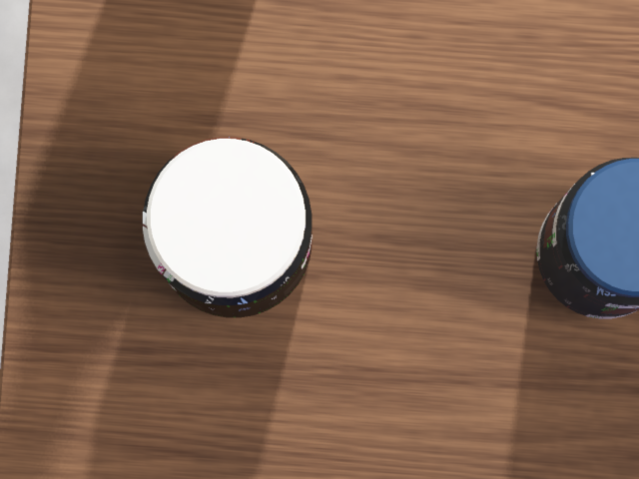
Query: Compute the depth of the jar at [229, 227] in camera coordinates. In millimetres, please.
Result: 1188mm
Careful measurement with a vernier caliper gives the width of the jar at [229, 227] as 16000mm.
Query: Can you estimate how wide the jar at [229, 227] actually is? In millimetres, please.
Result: About 85mm, going by the photo. Is 16000mm a typo?
